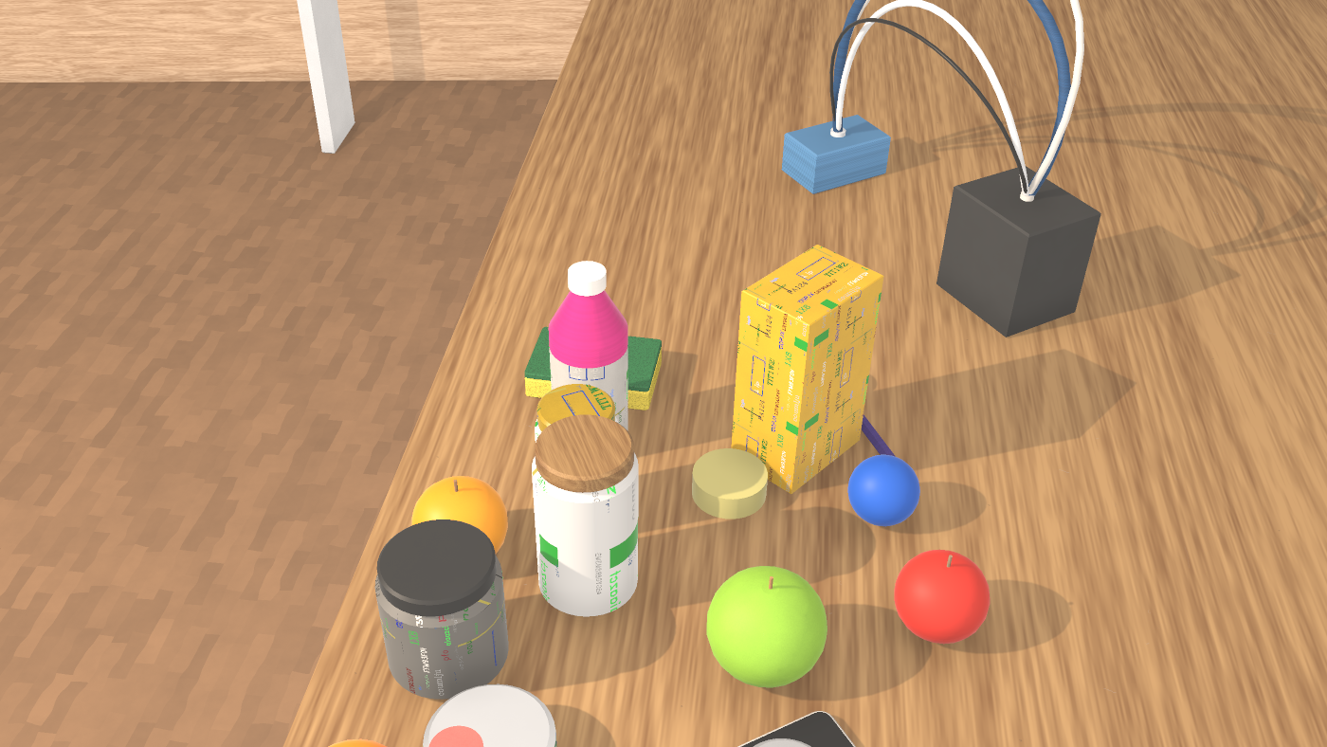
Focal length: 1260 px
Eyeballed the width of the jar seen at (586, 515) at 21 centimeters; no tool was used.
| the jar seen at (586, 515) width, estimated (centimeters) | 7.2 |
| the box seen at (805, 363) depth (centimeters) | 95.8 |
